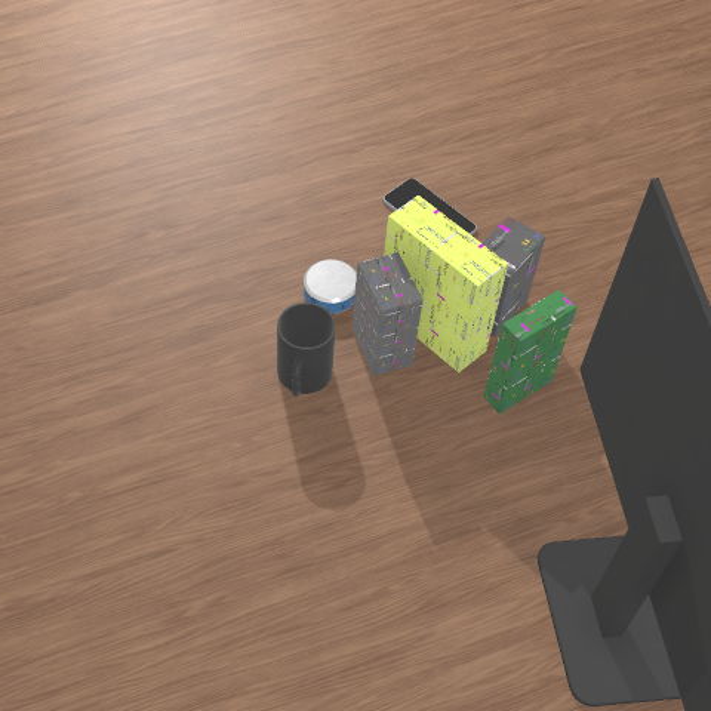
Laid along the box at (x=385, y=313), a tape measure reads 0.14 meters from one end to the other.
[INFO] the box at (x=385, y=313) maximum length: 0.14 meters
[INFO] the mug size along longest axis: 0.1 meters
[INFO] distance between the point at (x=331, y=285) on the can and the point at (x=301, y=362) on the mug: 0.15 meters
